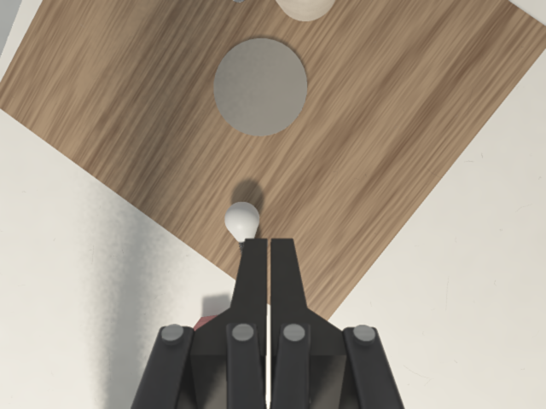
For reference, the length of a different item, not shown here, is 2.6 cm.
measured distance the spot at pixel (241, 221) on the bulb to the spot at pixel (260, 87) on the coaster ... 13.4 cm.
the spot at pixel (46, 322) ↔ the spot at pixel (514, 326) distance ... 51.1 cm.
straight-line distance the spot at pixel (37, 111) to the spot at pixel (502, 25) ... 47.2 cm.
